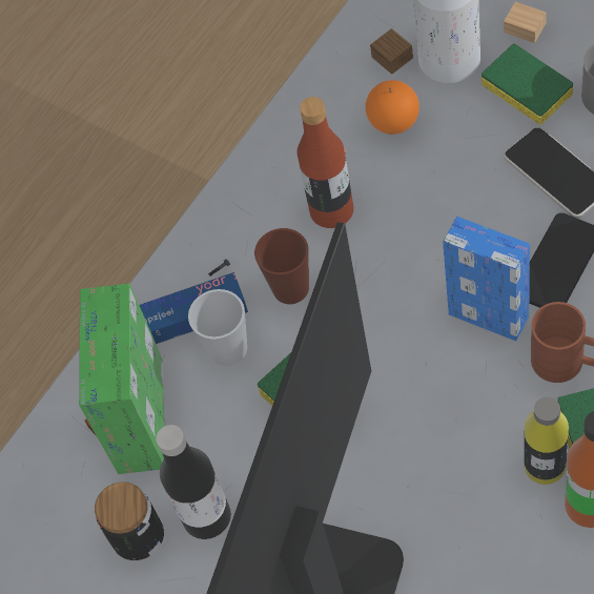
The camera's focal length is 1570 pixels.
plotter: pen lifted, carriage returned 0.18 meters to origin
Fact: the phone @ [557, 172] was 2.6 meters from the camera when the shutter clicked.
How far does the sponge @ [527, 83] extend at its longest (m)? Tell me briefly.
0.14 meters.

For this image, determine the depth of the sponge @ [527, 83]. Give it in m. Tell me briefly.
Depth: 2.66 meters.

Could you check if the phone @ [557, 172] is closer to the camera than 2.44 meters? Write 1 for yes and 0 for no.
0

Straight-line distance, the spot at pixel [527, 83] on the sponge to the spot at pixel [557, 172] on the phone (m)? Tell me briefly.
It comes to 0.18 meters.

